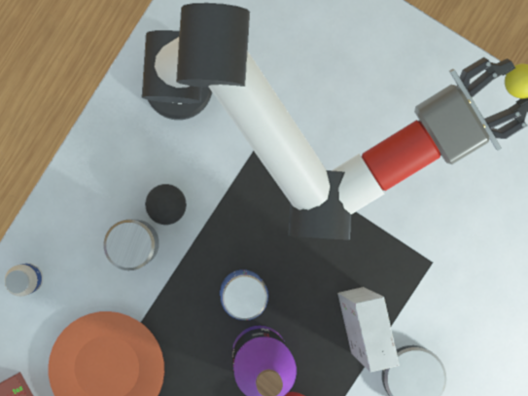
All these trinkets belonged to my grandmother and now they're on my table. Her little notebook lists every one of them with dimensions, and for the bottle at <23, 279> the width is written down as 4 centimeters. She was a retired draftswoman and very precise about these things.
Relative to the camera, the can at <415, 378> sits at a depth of 150 centimeters.
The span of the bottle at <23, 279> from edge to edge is 4 centimeters.
